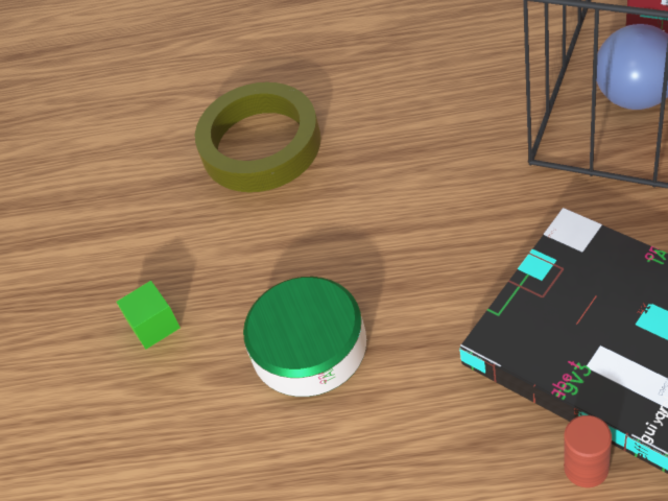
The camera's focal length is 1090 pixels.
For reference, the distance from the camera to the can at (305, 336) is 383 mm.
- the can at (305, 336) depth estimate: 383 mm
